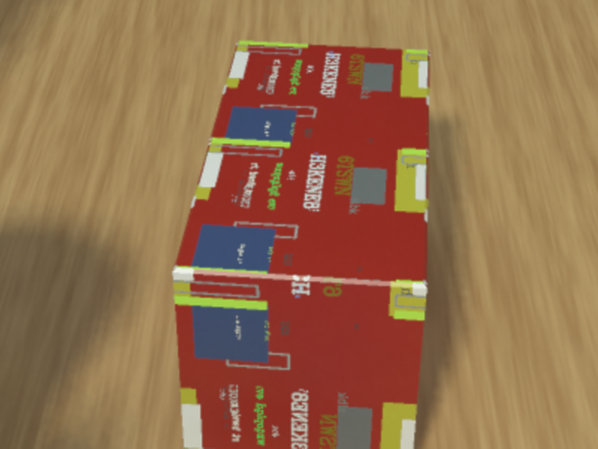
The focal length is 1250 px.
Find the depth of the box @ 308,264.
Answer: 311 mm.
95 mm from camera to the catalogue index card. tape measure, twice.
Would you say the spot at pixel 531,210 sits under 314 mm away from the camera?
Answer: No.
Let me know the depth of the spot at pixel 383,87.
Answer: 381 mm.
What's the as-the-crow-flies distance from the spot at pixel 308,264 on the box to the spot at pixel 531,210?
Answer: 161 mm.
